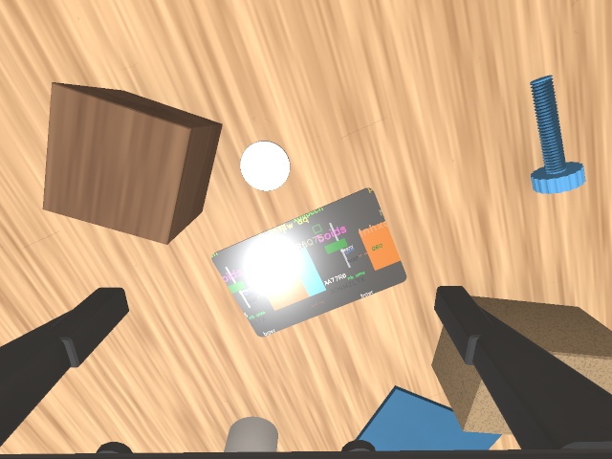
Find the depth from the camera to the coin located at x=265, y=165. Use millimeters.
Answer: It's about 150 mm away.
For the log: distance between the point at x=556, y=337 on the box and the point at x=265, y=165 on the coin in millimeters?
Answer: It's about 151 mm.
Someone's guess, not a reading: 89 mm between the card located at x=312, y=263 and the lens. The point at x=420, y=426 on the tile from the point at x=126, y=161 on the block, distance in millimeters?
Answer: About 211 mm.
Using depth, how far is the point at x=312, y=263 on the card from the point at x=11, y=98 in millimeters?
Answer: That's roughly 146 mm.
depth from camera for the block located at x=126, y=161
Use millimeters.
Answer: The camera is 111 mm from the block located at x=126, y=161.
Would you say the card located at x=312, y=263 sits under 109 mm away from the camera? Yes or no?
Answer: no
